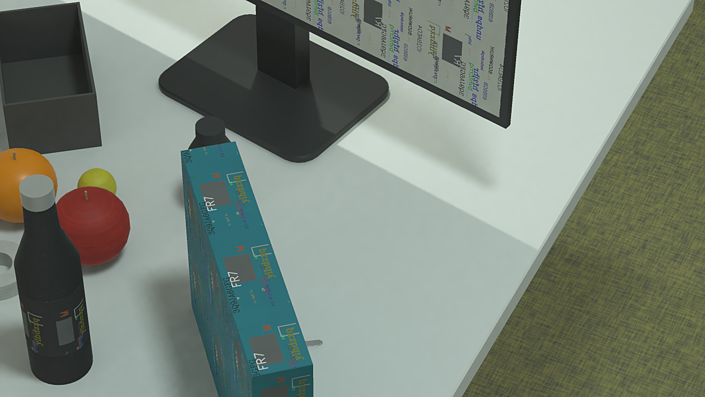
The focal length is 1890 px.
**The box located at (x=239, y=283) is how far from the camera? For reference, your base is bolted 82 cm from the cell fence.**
161 cm

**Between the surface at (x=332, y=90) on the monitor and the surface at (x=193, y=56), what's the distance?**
17 cm

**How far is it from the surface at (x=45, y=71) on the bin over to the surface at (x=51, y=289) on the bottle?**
48 cm

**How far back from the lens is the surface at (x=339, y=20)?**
197 cm

